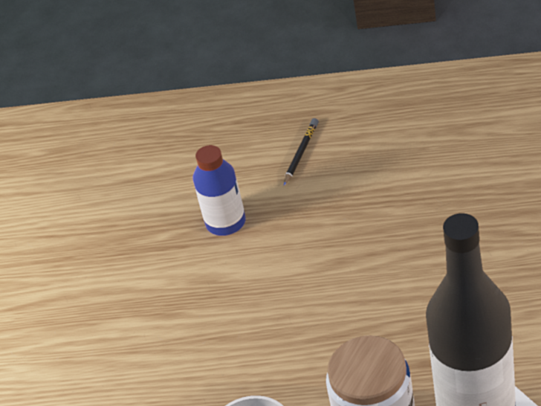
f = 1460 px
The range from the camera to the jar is 1.5 m.
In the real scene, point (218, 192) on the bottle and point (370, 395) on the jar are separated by 0.4 m, point to point.
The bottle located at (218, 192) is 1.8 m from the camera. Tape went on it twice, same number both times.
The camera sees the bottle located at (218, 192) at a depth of 1.8 m.
